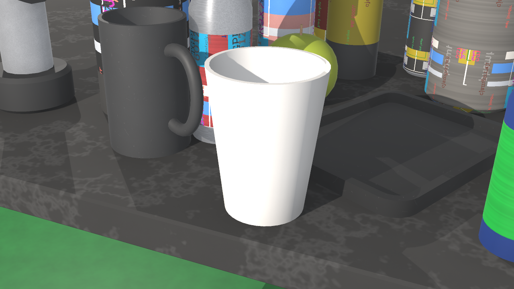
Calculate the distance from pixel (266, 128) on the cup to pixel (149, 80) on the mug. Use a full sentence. The direct distance between pixel (266, 128) on the cup and pixel (149, 80) on the mug works out to 13.6 cm.
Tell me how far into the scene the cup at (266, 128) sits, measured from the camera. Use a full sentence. Seen from the camera, the cup at (266, 128) lies at a depth of 33.6 cm.
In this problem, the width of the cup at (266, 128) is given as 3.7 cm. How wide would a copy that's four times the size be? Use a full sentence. It works out to 14.8 cm.
